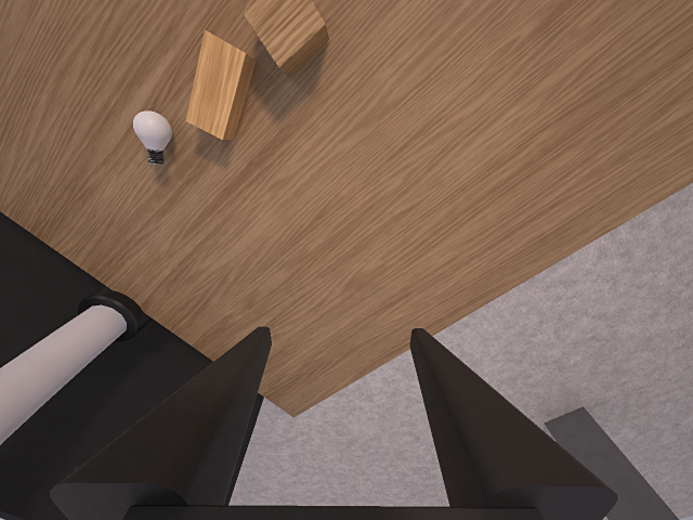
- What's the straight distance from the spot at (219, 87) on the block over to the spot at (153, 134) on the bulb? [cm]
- Roughly 9.2cm
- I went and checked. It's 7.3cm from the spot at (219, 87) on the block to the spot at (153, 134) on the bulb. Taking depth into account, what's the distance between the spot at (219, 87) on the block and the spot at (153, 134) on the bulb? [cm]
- 7.3cm
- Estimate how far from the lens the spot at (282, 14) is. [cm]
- Roughly 18.7cm
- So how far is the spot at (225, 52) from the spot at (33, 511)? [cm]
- Roughly 47.4cm
